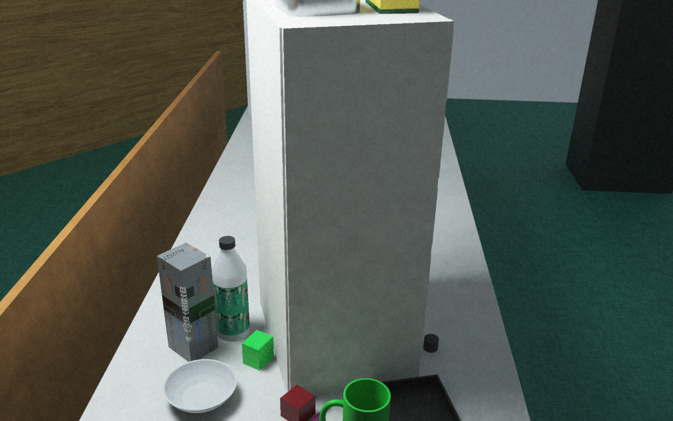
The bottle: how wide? 2.5 in
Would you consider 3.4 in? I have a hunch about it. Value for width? 2.5 in
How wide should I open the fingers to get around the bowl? 4.9 in
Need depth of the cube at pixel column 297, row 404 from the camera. 42.4 in
